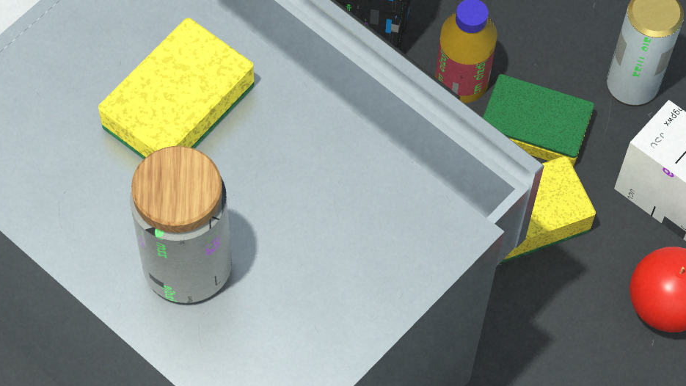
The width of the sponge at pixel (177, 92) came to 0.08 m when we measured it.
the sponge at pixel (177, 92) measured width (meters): 0.08
